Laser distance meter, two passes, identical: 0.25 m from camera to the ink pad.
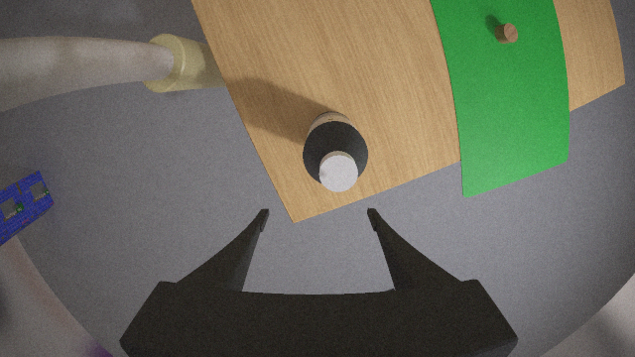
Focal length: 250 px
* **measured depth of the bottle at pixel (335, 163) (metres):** 0.19
